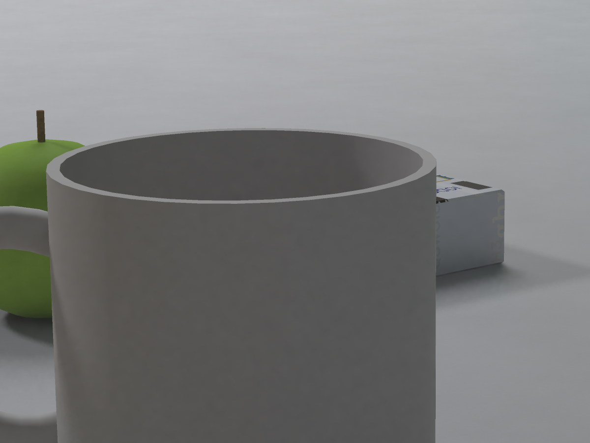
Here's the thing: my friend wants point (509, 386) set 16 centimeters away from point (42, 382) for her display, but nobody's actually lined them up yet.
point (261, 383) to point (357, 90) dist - 68.7 centimeters
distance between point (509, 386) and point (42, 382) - 13.5 centimeters
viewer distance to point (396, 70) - 114.8 centimeters
